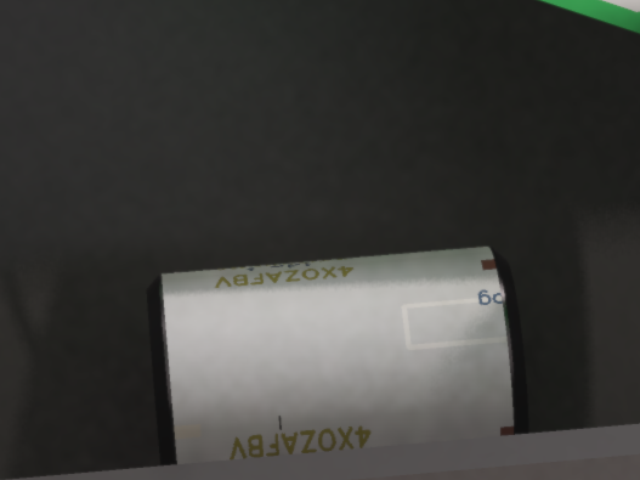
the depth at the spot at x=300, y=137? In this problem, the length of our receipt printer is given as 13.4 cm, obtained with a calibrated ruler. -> 109.7 cm
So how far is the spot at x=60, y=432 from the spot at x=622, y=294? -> 18.4 cm
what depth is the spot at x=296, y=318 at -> 100.1 cm
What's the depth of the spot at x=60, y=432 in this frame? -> 106.4 cm
